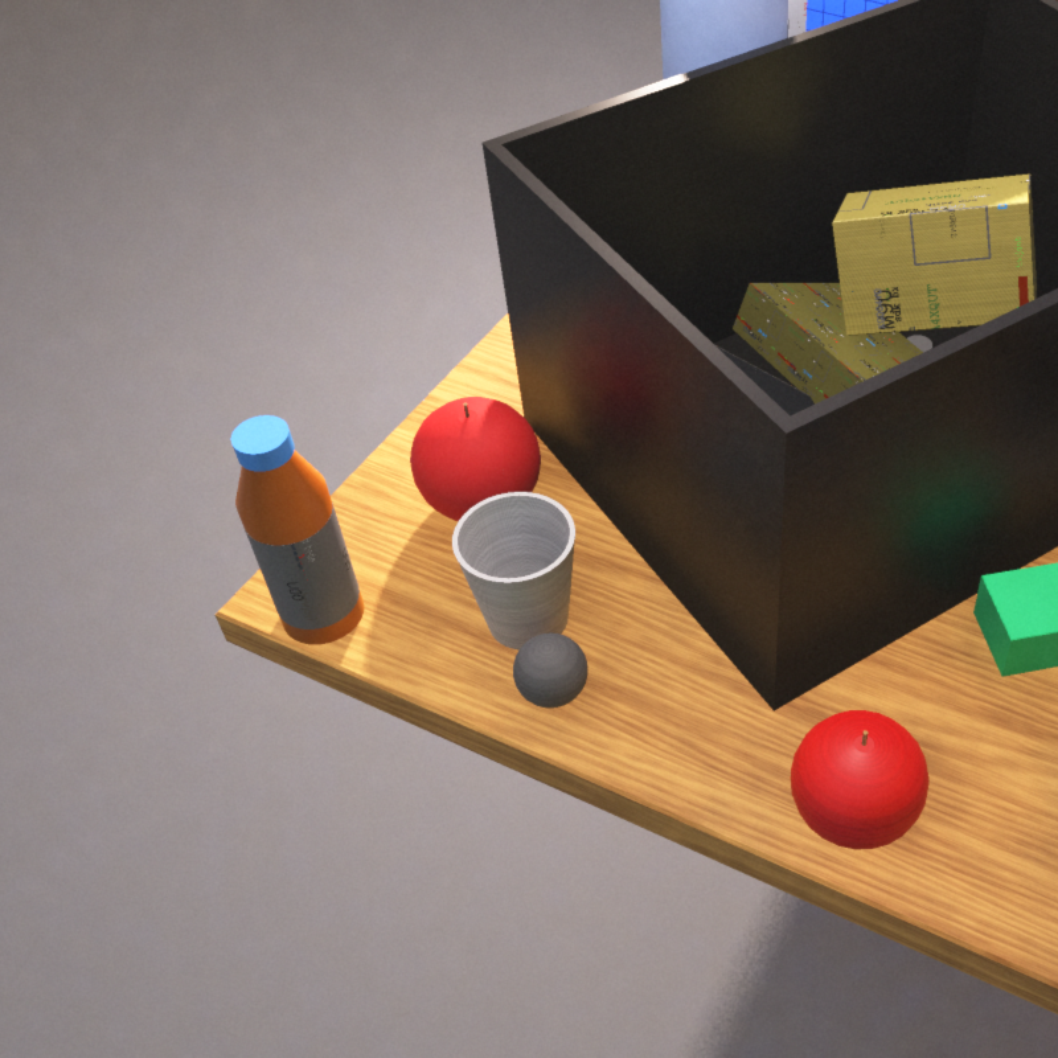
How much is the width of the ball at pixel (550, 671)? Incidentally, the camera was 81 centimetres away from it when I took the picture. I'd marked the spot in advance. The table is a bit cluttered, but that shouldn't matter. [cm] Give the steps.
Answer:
Distance ≈ 81.0 cm (as stated)
Edges: (513, 670), (587, 670)
Size in pixels = 587 − 513 = 74 px
Focal length ≈ 1320 px
Physical size = distance × size in pixels ÷ focal length = 81.0 × 74 ÷ 1320 = 4.5 cm
